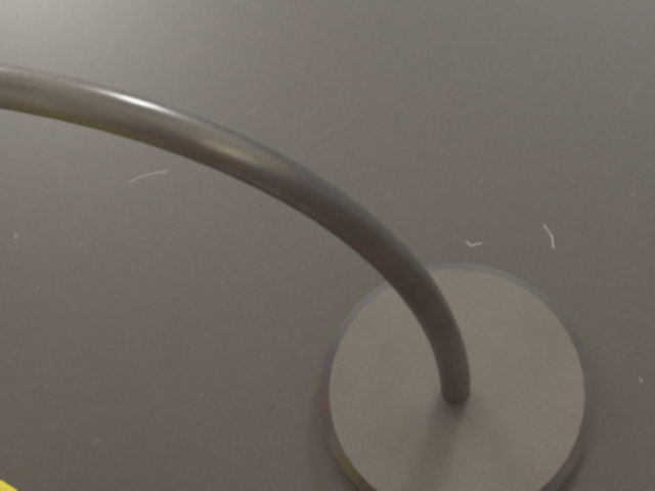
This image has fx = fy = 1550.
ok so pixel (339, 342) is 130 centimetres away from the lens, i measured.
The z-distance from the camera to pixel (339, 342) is 130 centimetres.
